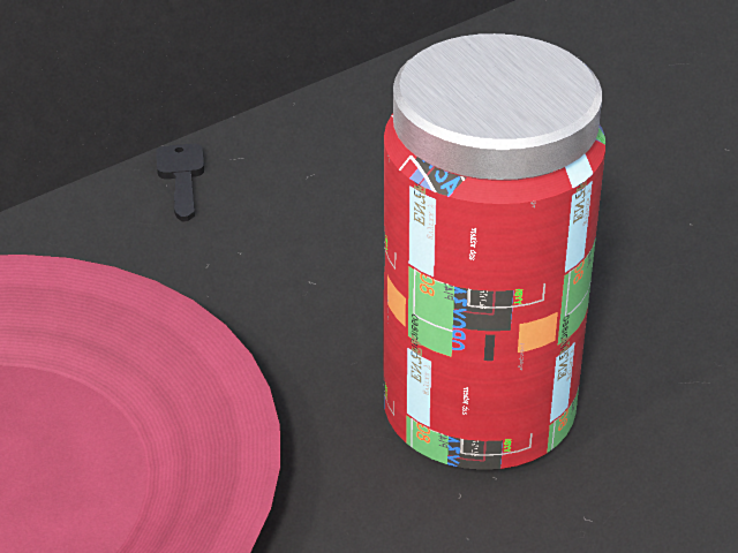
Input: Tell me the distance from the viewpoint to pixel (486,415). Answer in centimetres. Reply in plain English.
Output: Its depth is about 52 cm.
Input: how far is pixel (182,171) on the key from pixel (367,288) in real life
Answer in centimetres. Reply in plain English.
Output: About 11.1 cm apart.
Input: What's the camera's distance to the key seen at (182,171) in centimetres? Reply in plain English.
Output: Somewhere near 67.8 cm.
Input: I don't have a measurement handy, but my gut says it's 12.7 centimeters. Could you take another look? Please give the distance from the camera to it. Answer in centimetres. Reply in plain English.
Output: About 67.8 cm.
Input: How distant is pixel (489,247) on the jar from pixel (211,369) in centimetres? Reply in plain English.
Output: Around 13.6 cm.
